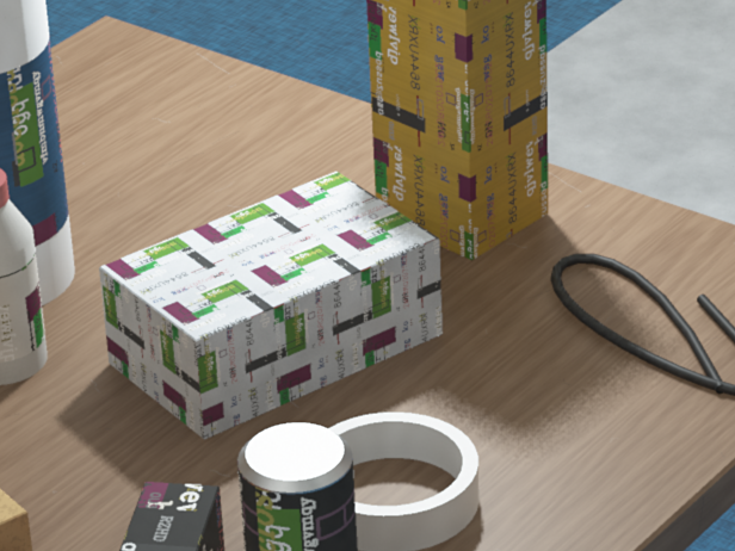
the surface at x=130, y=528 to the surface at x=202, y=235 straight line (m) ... 0.24
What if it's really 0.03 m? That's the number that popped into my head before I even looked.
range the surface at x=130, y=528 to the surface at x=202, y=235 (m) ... 0.24
